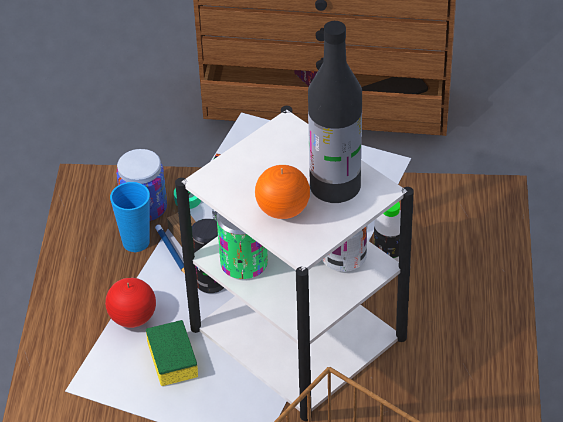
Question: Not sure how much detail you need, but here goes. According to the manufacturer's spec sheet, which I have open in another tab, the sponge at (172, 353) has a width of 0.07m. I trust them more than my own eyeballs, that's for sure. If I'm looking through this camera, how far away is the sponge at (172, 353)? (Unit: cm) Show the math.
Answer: Physical size = 7.0 cm, as given
Edges: (153, 358), (191, 346)
Size in the image = √((191 - 153)² + (358 - 346)²) = 40 px
Focal length ≈ 1620 px
Depth = focal length · physical size / size in the image = 1620 · 7.0 / 40 = 283.5 cm
